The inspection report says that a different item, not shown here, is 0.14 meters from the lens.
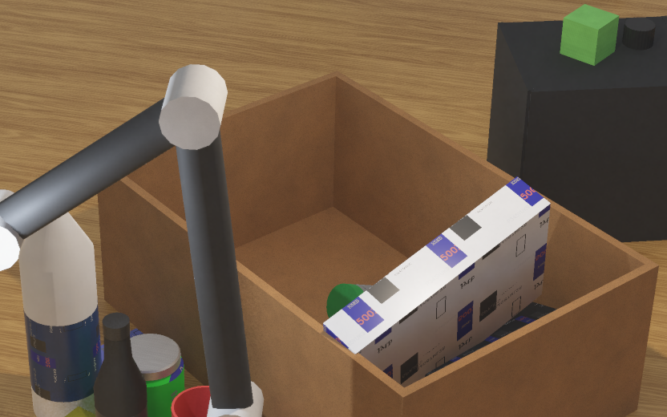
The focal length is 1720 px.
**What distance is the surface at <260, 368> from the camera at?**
2 meters.

